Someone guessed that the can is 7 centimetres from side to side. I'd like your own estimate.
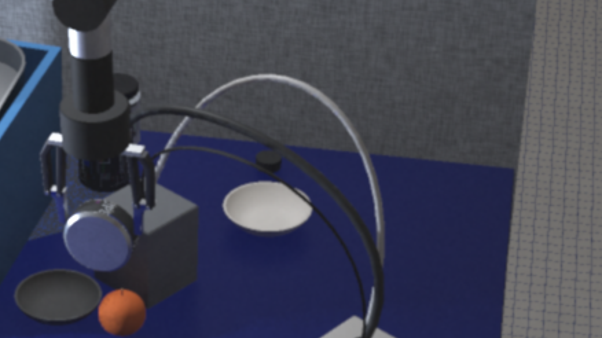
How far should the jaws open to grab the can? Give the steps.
Depth ≈ 249.6 cm
Edge pixels: (70, 217), (132, 252)
Size in pixels = √((132 - 70)² + (252 - 217)²) = 71 px
Focal length ≈ 2120 px
Physical size = depth × size in pixels / focal length = 249.6 × 71 / 2120 = 8.4 cm
